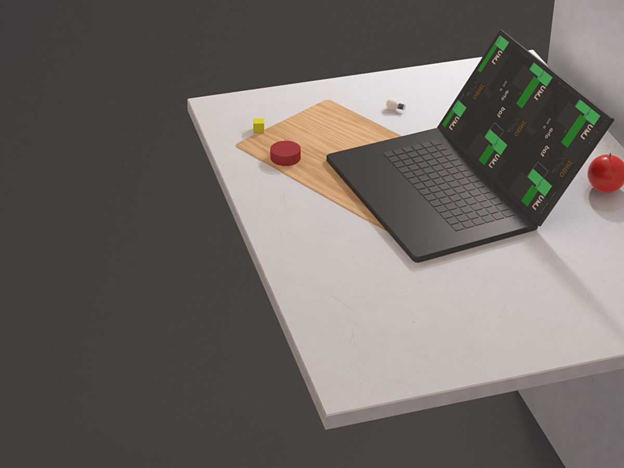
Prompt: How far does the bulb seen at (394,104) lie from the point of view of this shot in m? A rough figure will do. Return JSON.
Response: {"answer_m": 2.5}

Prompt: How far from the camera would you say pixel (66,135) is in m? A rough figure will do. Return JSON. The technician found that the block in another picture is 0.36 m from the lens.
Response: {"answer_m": 4.2}

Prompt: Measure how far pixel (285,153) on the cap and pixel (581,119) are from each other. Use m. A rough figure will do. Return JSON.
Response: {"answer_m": 0.5}

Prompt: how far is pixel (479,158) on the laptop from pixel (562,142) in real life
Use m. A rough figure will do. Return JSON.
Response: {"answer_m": 0.2}

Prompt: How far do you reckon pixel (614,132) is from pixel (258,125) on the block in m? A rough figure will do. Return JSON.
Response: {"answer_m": 0.7}

